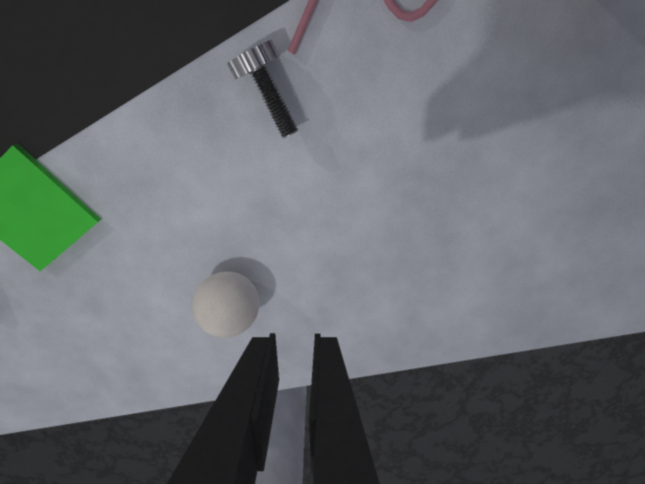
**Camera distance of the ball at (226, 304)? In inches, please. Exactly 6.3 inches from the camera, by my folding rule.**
6.3 inches.

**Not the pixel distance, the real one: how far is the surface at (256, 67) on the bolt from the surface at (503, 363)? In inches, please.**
34.8 inches.

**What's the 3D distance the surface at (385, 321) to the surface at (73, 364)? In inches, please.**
6.5 inches.

